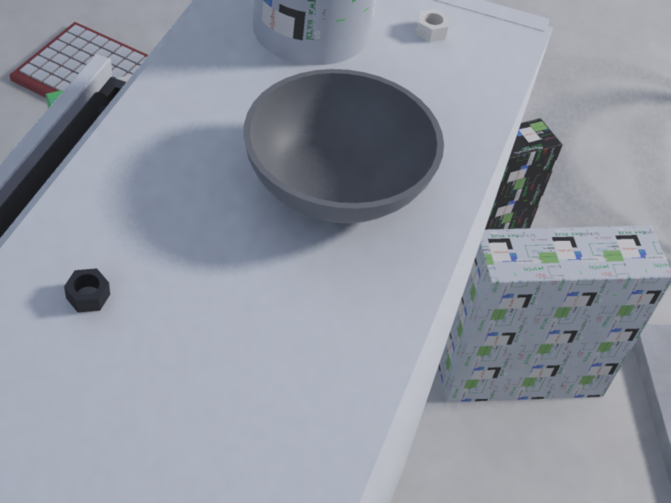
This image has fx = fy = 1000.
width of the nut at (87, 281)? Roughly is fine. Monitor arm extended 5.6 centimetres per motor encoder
roughly 2 centimetres

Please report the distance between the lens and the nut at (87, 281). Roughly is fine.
roughly 42 centimetres

